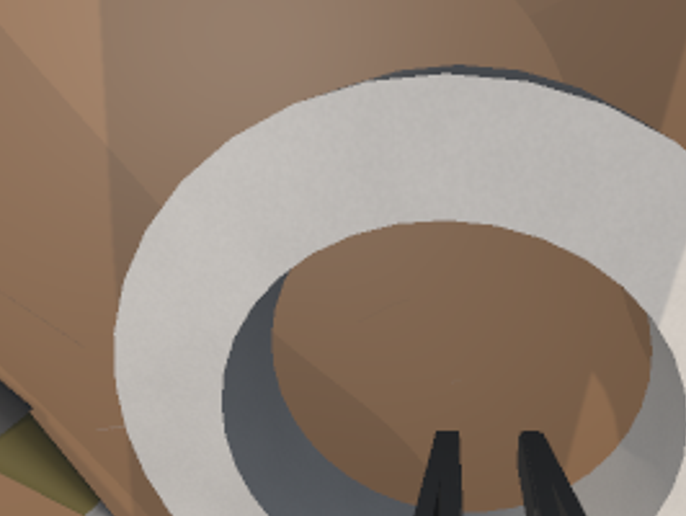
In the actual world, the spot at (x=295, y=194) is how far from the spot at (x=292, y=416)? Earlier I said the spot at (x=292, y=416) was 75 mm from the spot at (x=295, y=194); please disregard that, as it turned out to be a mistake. Approximately 61 mm.
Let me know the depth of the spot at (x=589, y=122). Looks like 69 mm.
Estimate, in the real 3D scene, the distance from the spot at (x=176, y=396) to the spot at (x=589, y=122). My estimate is 75 mm.
